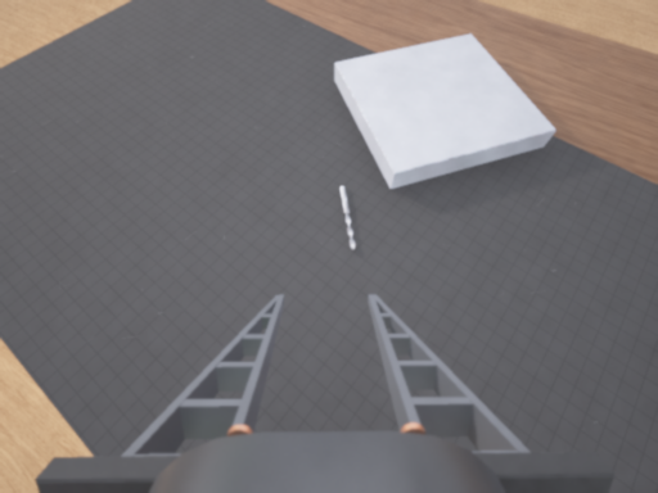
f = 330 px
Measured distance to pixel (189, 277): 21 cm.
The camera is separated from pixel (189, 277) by 21 cm.
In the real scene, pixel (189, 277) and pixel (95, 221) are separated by 8 cm, point to point.
